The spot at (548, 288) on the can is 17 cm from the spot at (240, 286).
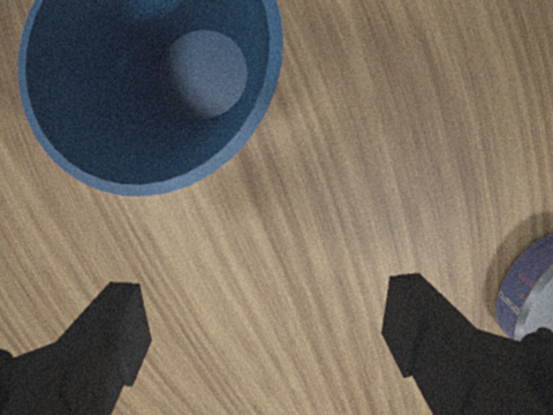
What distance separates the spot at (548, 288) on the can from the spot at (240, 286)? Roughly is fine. 17 cm
